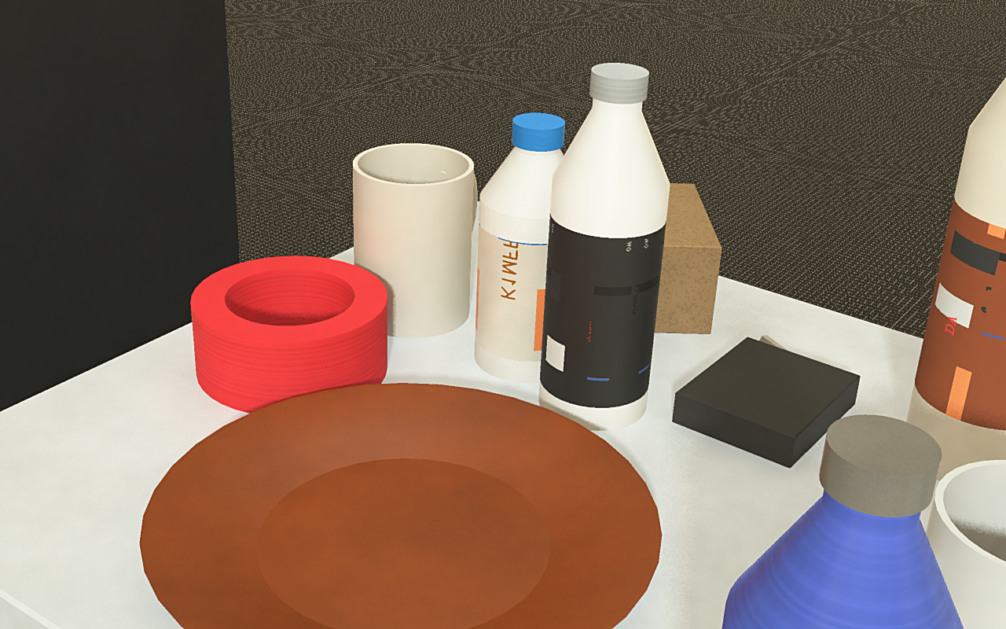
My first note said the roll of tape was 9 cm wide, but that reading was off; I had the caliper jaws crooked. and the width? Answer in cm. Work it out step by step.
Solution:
Depth ≈ 74.2 cm
Edges: (193, 340), (387, 325)
Size in the image = √((387 − 193)² + (340 − 325)²) = 195 px
Focal length ≈ 1280 px
Physical size = depth × size in the image ÷ focal length = 74.2 × 195 ÷ 1280 = 11.3 cm
